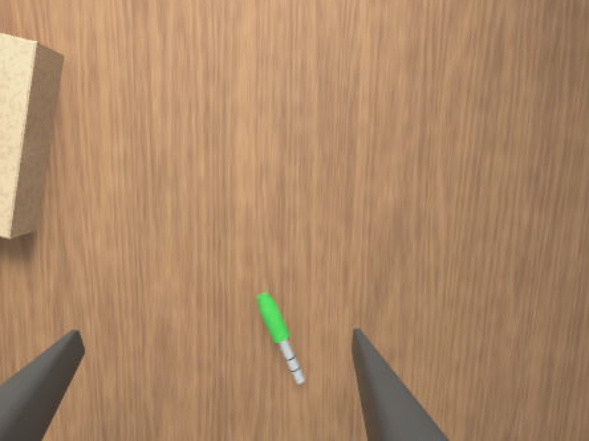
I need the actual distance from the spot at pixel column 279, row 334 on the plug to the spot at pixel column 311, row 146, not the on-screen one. 10.7 centimetres
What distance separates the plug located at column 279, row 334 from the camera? 23 centimetres
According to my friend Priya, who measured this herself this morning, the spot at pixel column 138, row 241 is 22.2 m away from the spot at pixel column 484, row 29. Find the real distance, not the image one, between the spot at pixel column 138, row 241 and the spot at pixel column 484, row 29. It looks closer to 22.2 centimetres, so I'd double-check that 22.2 m.
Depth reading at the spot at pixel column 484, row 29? 22.1 centimetres
